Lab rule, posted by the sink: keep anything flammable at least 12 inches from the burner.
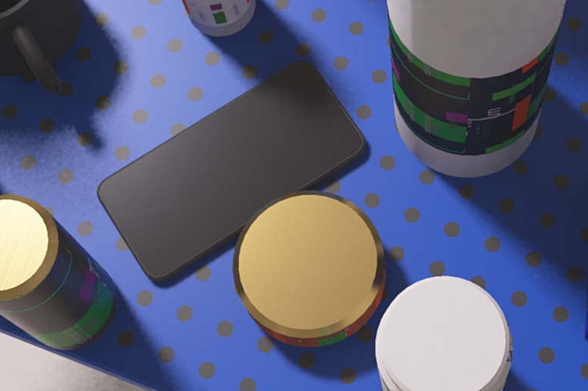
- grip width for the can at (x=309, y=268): 3.3 inches
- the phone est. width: 2.6 inches
